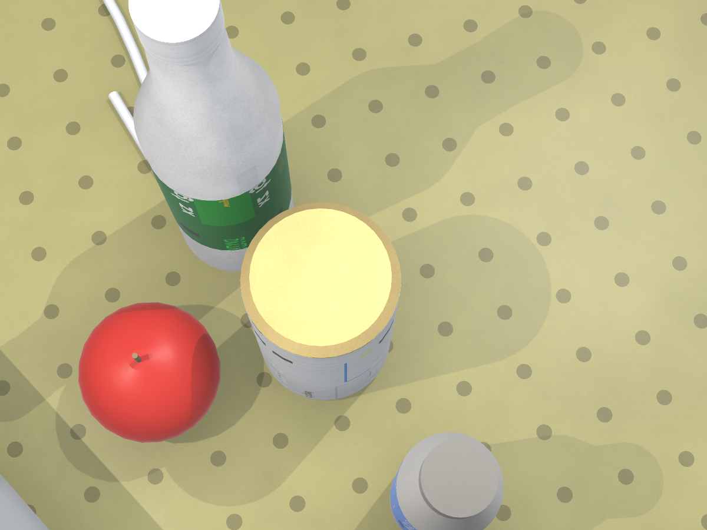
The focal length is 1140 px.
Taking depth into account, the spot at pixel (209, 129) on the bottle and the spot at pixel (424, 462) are 15 cm apart.
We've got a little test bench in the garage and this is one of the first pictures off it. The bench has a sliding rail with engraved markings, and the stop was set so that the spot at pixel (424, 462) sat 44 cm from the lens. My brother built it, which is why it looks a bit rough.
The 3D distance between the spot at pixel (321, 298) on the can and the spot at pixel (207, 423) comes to 14 cm.
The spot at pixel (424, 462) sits 44 cm from the camera.
